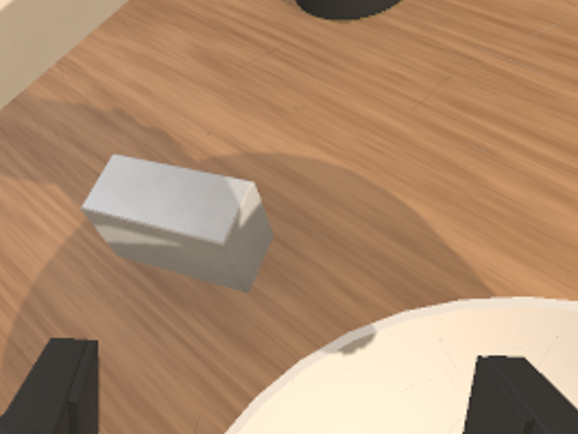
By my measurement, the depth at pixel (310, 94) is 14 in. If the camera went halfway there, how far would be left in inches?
That would be 7 in.
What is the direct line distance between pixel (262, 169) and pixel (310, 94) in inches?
Straight line: 2.1 in.
